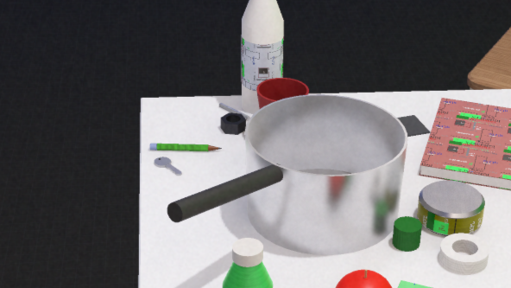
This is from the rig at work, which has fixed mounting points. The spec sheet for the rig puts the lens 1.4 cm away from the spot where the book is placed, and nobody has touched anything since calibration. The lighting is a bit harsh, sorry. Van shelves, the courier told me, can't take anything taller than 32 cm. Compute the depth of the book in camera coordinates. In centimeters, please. That 1.4 cm doesn't fit this picture. I'd estimate 148 cm.
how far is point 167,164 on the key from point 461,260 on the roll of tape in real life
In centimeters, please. 43 cm
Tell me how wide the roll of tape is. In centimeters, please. 6 cm
